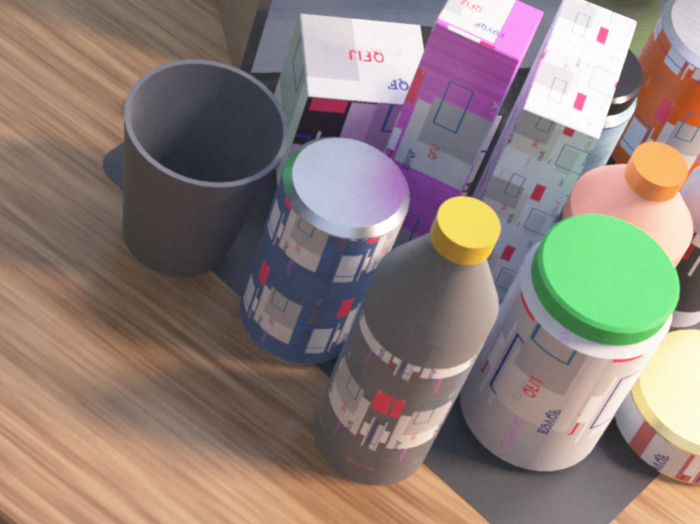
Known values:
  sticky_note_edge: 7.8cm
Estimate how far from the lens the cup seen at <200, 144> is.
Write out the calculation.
True span ≈ 11.8 cm
Edge pixels: (204, 272), (207, 60)
Span in the image = √((207 − 204)² + (272 − 60)²) = 212 px
Focal length ≈ 1940 px
Depth = focal length × true span / span in the image = 1940 × 11.8 / 212 = 108.0 cm
